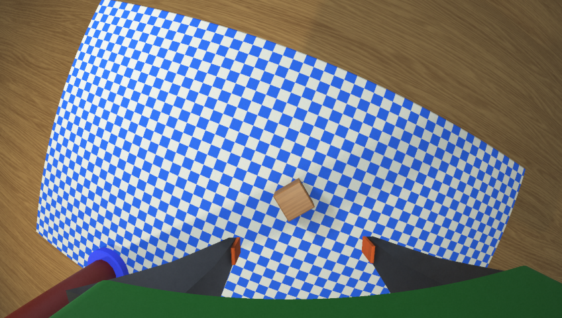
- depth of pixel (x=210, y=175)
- About 412 millimeters.
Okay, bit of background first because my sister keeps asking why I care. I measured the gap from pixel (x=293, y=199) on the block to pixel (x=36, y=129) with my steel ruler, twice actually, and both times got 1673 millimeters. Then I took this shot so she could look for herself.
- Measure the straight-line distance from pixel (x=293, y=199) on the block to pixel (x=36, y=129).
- 1673 millimeters.
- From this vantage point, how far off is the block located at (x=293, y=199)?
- About 393 millimeters.
